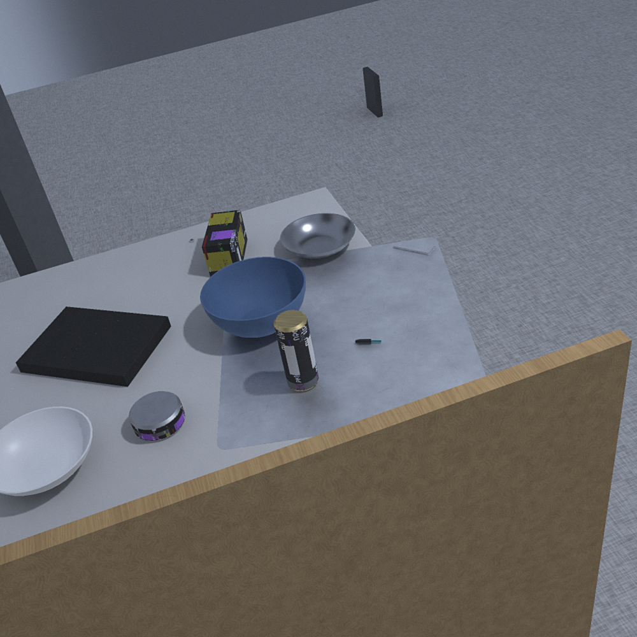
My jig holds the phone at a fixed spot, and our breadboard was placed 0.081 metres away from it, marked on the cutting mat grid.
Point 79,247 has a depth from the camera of 3.4 metres.
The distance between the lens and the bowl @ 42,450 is 1.2 metres.
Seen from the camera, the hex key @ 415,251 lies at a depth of 1.5 metres.
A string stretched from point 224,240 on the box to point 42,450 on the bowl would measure 0.5 metres.
